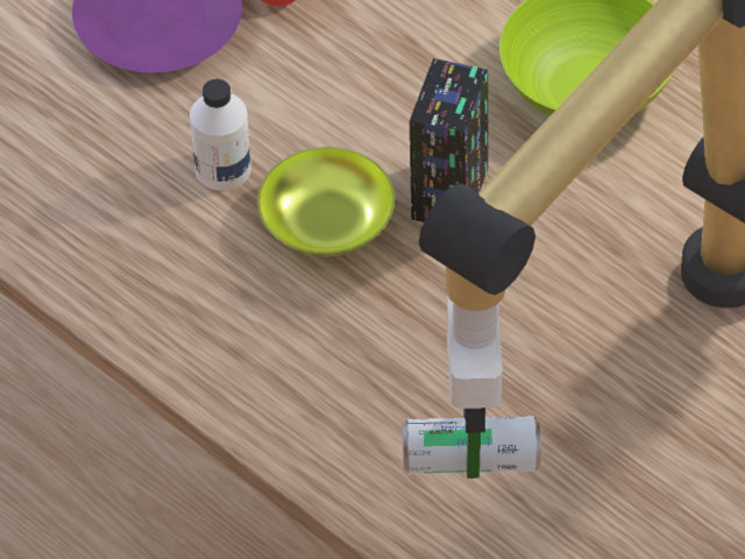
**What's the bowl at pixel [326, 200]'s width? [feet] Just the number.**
0.5

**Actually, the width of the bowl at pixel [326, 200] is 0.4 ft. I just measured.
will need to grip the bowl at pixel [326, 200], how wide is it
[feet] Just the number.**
0.4

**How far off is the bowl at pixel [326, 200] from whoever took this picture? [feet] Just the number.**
11.2

